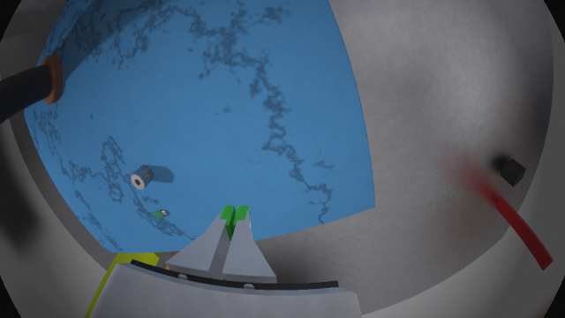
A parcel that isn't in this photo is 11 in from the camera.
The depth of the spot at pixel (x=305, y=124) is 7.5 in.
